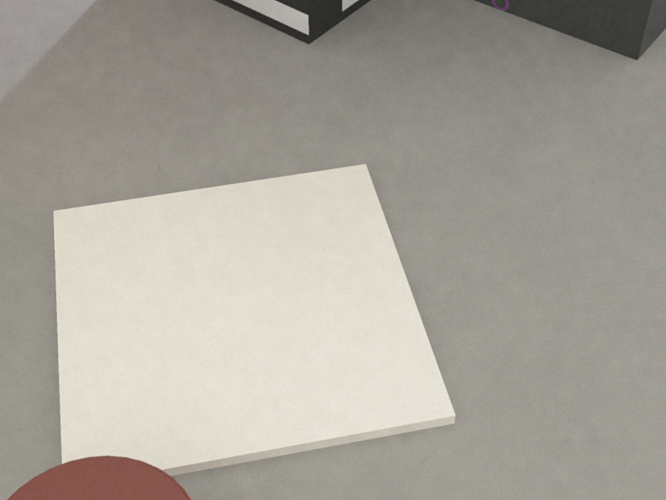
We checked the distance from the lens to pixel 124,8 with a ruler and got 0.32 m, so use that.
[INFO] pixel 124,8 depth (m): 0.32
